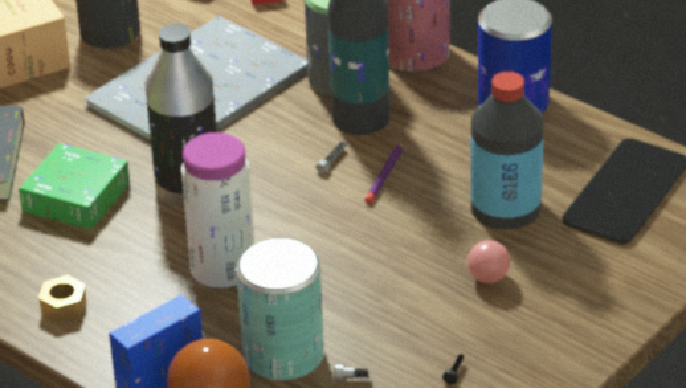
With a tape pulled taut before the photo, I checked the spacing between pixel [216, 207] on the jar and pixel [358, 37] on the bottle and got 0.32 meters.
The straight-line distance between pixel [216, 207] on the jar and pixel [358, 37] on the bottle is 0.32 meters.
